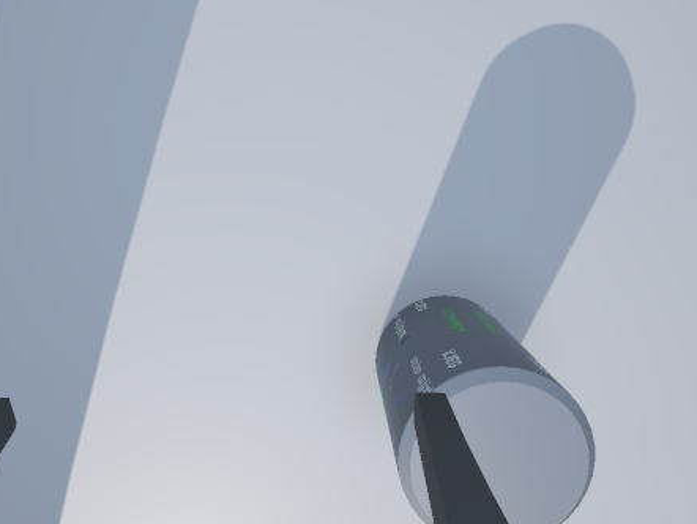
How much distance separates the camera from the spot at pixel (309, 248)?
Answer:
About 312 millimetres.
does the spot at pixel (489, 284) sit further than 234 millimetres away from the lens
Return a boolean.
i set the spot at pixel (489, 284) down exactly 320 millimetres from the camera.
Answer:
True.
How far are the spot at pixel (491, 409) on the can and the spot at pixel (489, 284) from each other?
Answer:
I get 116 millimetres.
